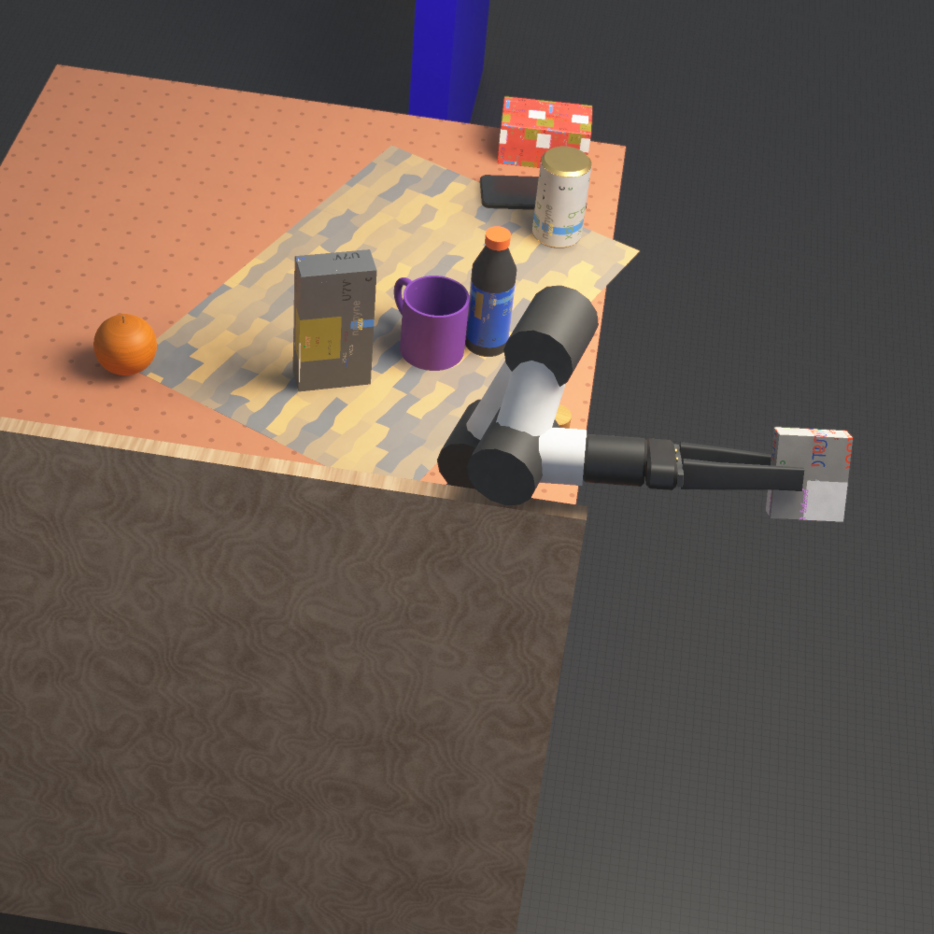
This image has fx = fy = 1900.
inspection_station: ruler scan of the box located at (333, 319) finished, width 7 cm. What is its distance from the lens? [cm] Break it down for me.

True span = 7.0 cm (given)
Endpoints: (293, 319), (373, 321)
Span in pixels = sqrt((373 - 293)^2 + (321 - 319)^2) = 80 px
Depth = focal length * true span / span in pixels = 1900 * 7.0 / 80 = 166.2 cm
